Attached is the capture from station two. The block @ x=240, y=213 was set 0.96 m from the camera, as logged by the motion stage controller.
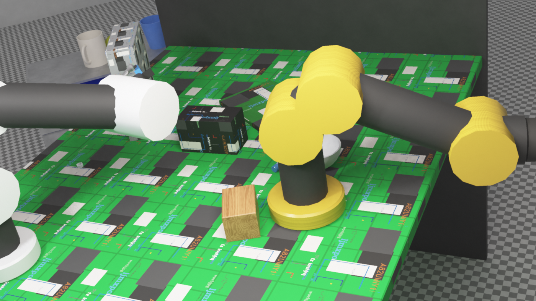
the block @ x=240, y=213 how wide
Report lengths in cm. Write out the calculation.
Depth ≈ 96.0 cm (your figure)
Edge pixels: (221, 216), (258, 210)
Size in pixels = √((258 - 221)² + (216 - 210)²) = 37 px
Focal length ≈ 740 px
True size = depth · size in pixels / focal length = 96.0 · 37 / 740 = 4.8 cm
